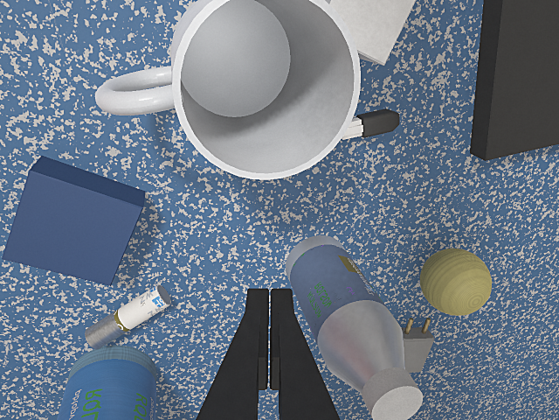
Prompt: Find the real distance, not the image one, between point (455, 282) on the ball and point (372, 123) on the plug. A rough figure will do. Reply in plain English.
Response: Straight-line distance, point (455, 282) on the ball to point (372, 123) on the plug: 14 centimetres.

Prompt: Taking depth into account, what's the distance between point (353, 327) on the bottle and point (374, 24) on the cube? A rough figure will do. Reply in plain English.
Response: The 3D distance between point (353, 327) on the bottle and point (374, 24) on the cube comes to 17 centimetres.

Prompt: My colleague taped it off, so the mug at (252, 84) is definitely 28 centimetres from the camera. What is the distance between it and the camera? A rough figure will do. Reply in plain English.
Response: The range from the camera to the mug at (252, 84) is 28 centimetres.

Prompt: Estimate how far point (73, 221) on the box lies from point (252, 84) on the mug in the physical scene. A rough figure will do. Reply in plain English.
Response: The vector from point (252, 84) on the mug to point (73, 221) on the box has a length of 15 centimetres.

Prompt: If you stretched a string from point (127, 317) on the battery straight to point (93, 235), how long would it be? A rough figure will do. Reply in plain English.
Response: The direct distance between point (127, 317) on the battery and point (93, 235) works out to 8 centimetres.

